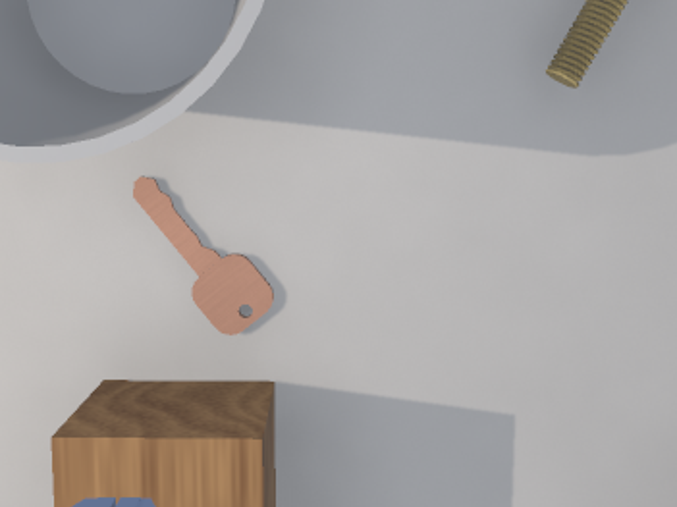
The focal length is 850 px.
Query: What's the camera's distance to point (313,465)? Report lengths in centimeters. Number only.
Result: 25.1
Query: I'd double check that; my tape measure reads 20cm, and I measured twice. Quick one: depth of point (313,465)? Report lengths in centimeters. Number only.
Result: 20
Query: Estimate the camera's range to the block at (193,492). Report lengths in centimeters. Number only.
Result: 16
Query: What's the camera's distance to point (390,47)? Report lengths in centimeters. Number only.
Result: 18.7
